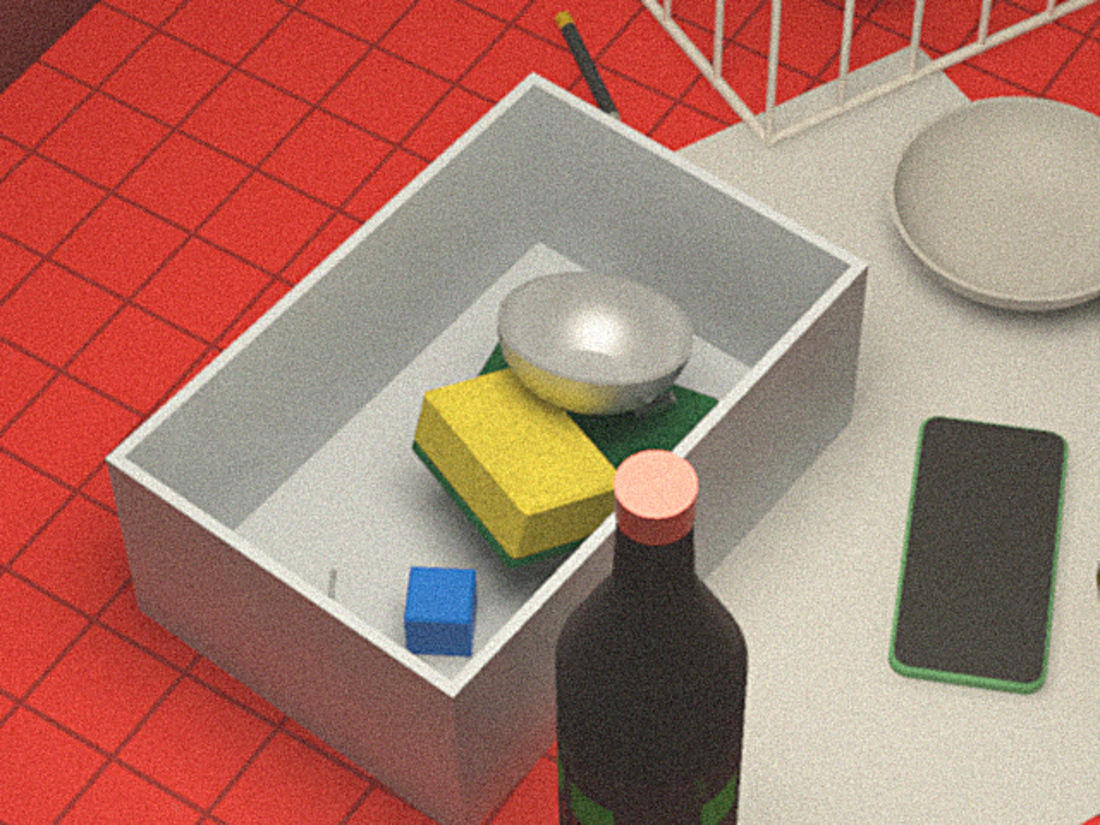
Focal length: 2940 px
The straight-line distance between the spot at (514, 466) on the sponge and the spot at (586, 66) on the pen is 337 millimeters.
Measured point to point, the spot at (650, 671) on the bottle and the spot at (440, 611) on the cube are 252 millimeters apart.
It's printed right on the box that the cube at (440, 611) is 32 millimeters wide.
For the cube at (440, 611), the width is 32 millimeters.
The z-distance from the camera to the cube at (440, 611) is 1366 millimeters.
